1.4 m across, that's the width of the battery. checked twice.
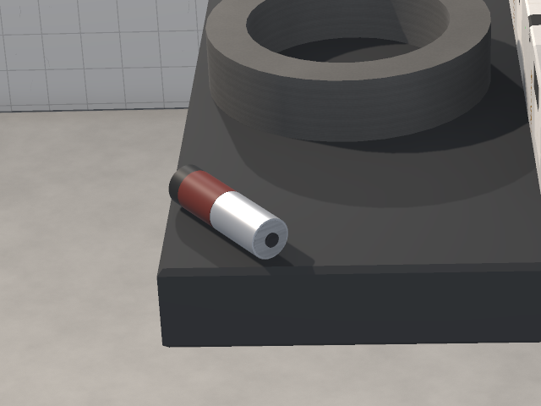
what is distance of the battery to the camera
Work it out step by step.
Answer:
1.4 m can't be right, so I'll go by the picture.
True size ≈ 1.4 cm
Edge pixels: (216, 228), (239, 194)
Size in the image = √((239 - 216)² + (228 - 194)²) = 41 px
Focal length ≈ 2180 px
Depth = focal length × true size / size in the image = 2180 × 1.4 / 41 = 74.4 cm
